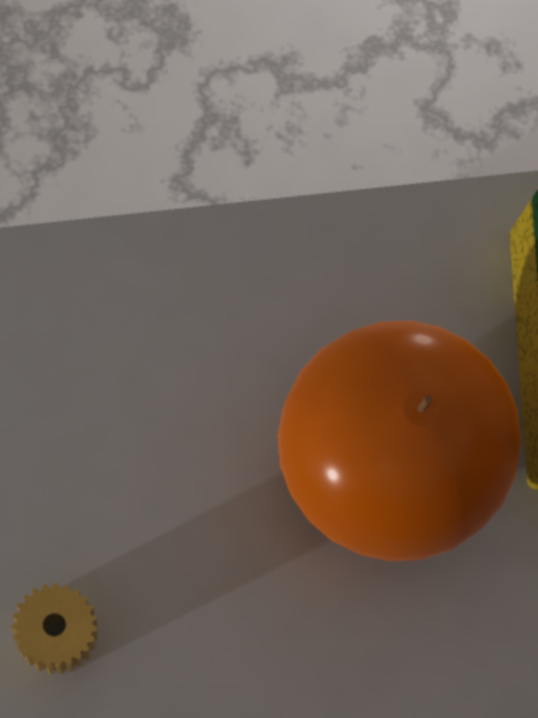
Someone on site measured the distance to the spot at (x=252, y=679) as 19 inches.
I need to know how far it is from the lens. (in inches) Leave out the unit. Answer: 19
